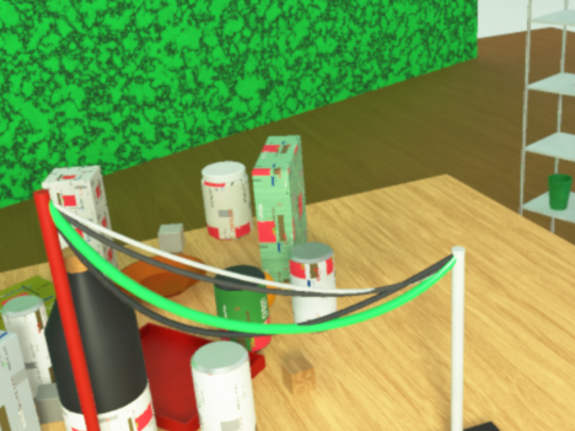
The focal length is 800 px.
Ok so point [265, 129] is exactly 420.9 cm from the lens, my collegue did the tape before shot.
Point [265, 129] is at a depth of 420.9 cm.
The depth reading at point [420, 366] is 98 cm.
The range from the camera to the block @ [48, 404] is 93 cm.
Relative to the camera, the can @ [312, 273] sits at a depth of 103.2 cm.
